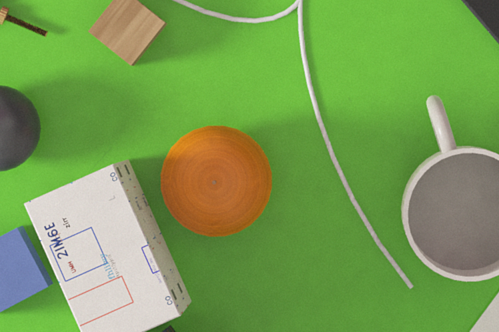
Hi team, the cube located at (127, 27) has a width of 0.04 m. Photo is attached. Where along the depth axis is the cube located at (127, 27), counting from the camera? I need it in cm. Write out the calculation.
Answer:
Actual size = 4.0 cm (given)
Opposite edges: (105, 9), (149, 45)
Size in pixels = √((149 - 105)² + (45 - 9)²) = 57 px
Focal length ≈ 3960 px
Depth = focal length × actual size / size in pixels = 3960 × 4.0 / 57 = 277.9 cm
